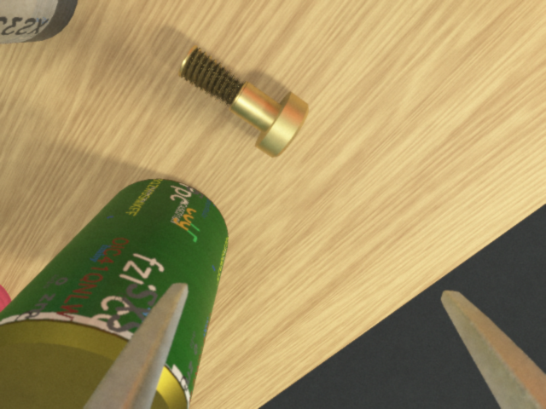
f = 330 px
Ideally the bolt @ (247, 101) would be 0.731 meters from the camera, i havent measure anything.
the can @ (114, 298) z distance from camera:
0.107 meters
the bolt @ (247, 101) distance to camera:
0.146 meters
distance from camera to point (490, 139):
0.175 meters
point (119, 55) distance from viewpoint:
0.16 meters
